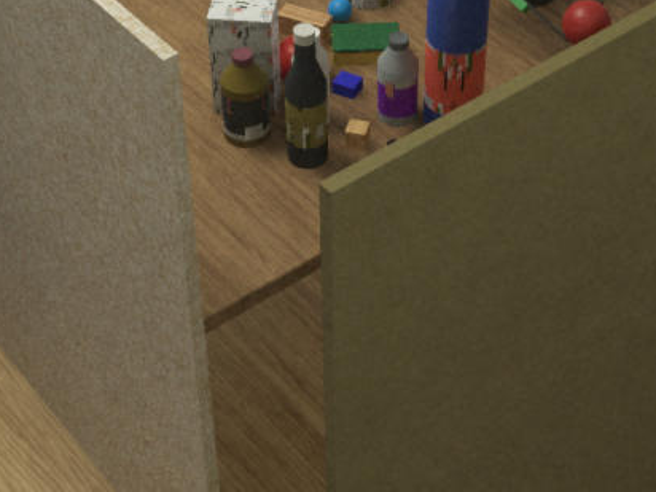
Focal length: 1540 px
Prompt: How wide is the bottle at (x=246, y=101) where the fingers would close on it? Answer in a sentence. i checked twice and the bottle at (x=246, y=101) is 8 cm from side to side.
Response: It's 8 cm.

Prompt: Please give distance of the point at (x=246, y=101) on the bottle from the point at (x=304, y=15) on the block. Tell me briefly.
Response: Straight line: 35 cm.

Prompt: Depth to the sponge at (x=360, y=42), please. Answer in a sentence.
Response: That's 289 cm.

